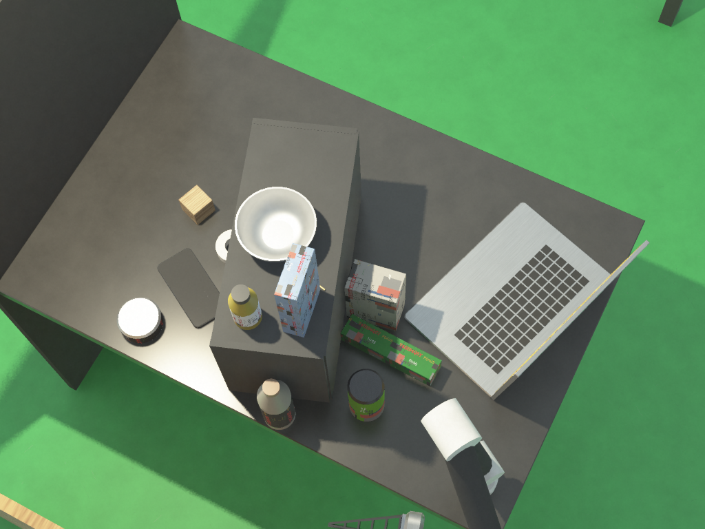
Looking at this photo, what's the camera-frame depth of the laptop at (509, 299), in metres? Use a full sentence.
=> The distance between the lens and the laptop at (509, 299) is 2.16m.
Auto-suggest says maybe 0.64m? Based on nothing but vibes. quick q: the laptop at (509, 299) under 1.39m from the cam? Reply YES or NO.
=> NO
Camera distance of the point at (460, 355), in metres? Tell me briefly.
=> The depth at the point at (460, 355) is 2.12m.
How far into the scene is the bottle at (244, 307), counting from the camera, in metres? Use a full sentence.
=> Seen from the camera, the bottle at (244, 307) lies at a depth of 1.81m.
